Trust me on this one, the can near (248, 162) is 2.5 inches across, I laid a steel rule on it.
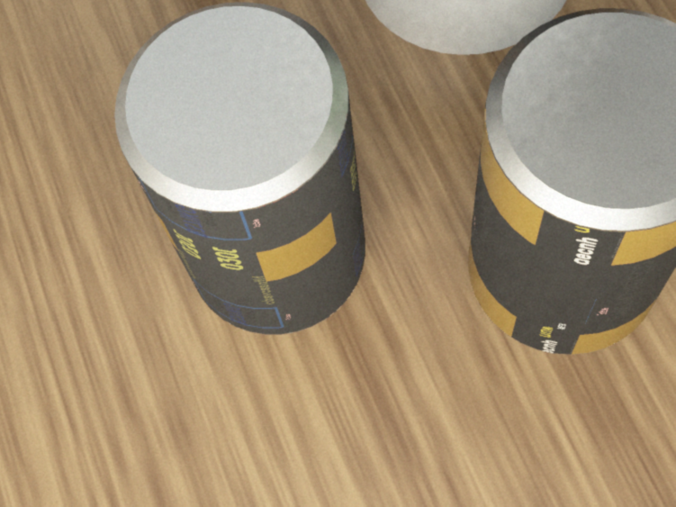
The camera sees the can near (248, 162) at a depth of 11.7 inches.
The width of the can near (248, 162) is 2.5 inches.
